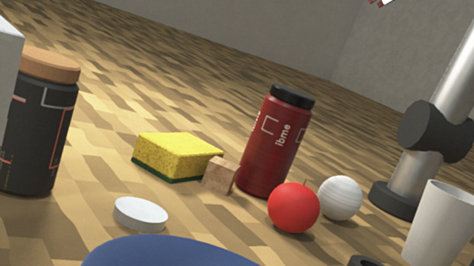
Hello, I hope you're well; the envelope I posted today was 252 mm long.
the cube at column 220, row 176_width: 39 mm
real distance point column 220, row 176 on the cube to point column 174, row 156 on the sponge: 70 mm
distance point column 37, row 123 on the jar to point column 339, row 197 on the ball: 425 mm
